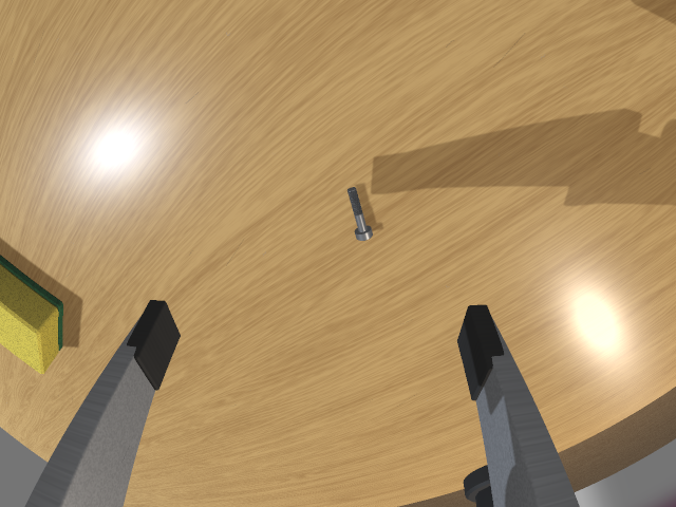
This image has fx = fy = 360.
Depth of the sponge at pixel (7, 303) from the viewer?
17.3 centimetres.
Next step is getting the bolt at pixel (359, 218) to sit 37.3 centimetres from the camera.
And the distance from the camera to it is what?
15.2 centimetres from the camera.
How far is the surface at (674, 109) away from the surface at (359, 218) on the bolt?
Somewhere around 17.1 centimetres.
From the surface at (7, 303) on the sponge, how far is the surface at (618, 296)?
Around 40 centimetres.
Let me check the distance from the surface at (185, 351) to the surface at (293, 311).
Close to 8.8 centimetres.
